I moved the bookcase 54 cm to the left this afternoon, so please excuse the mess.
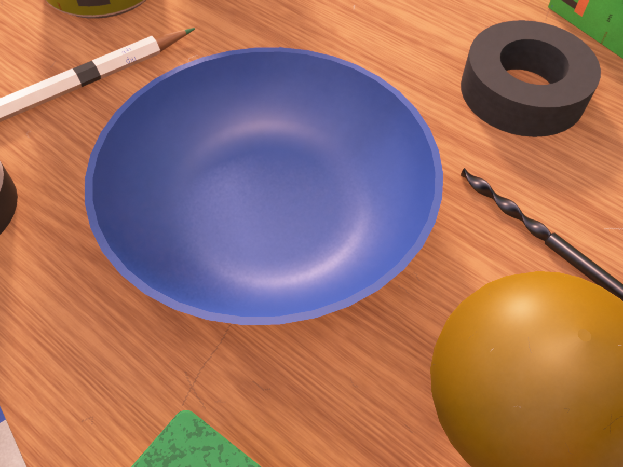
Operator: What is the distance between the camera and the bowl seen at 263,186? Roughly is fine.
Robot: around 26 cm
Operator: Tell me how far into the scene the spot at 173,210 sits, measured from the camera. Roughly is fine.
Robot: around 25 cm
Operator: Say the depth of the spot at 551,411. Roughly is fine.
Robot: around 15 cm
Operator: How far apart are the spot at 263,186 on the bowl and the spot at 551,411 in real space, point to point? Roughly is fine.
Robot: around 15 cm
